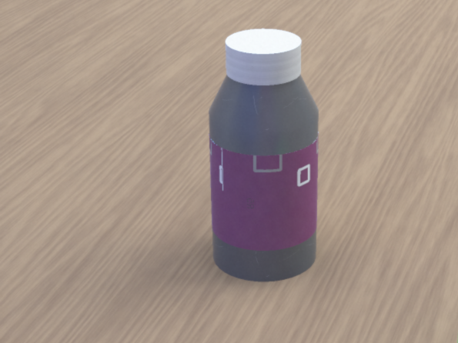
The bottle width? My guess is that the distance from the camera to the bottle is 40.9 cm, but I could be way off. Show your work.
Distance from the camera ≈ 42.8 cm
Endpoints: (210, 155), (317, 155)
Span in the image = 317 - 210 = 107 px
Focal length ≈ 1050 px
True span = distance from the camera · span in the image / focal length = 42.8 · 107 / 1050 = 4.4 cm
